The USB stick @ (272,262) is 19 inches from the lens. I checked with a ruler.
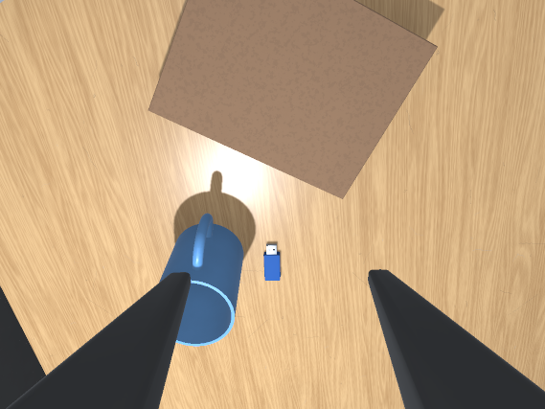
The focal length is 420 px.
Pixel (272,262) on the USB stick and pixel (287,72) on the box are 9 inches apart.
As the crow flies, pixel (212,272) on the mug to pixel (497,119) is 13 inches.
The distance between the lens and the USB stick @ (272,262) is 19 inches.
